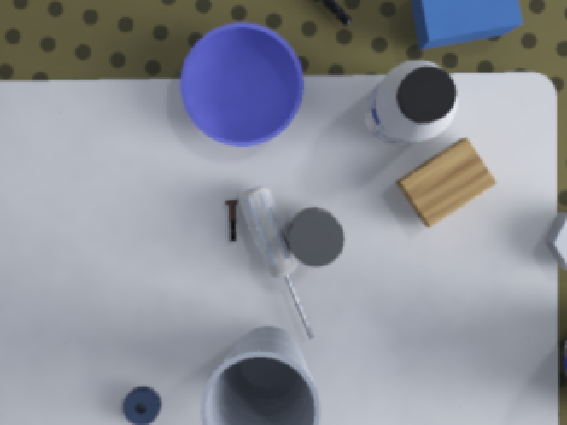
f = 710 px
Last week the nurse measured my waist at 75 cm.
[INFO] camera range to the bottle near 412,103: 37 cm
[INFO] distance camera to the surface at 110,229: 48.8 cm
